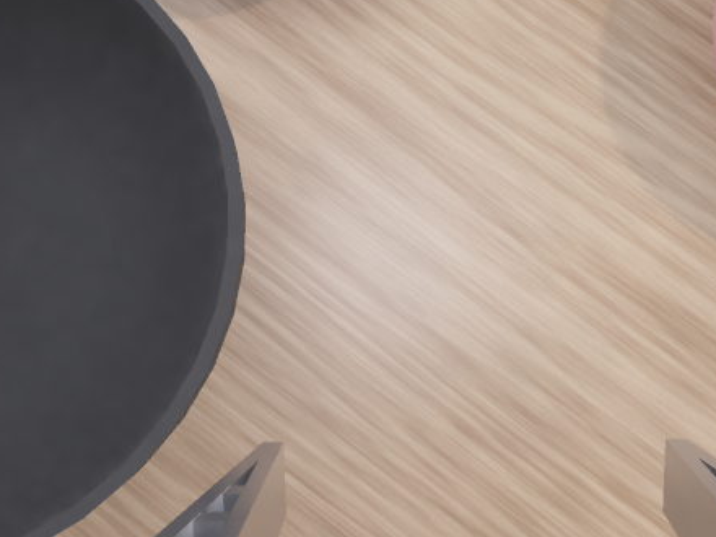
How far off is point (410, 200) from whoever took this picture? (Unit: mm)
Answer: approximately 211 mm
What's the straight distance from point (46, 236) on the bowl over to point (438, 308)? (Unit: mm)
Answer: approximately 103 mm
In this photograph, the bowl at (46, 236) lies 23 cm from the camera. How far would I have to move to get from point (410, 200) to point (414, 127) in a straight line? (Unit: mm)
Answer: approximately 22 mm
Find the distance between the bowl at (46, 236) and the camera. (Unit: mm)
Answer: 230 mm
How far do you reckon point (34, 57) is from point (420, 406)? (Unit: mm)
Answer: approximately 144 mm
